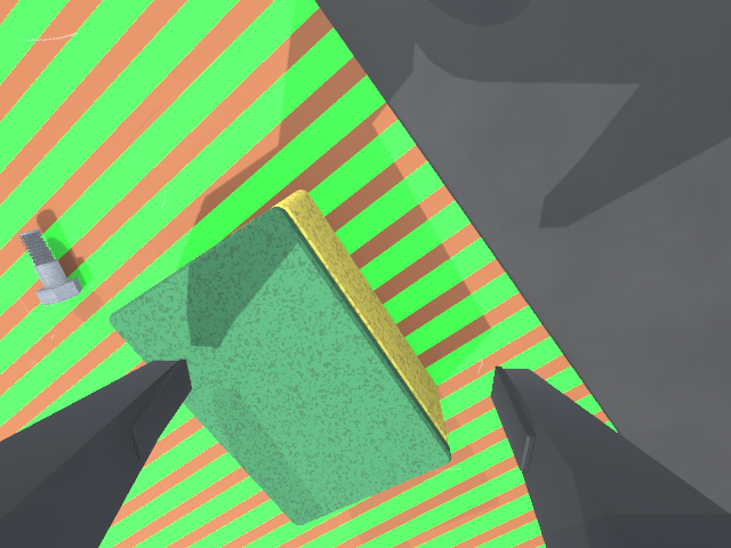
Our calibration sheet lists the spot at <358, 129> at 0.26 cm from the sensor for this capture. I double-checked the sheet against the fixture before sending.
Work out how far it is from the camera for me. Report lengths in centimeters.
It looks closer to 13.4 cm, so I'd double-check that 0.26 cm.

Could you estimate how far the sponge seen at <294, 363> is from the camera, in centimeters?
Its depth is about 12.1 cm.

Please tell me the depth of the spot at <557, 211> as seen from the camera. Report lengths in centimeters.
Depth: 14.2 cm.

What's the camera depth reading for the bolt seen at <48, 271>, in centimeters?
Looks like 14.8 cm.

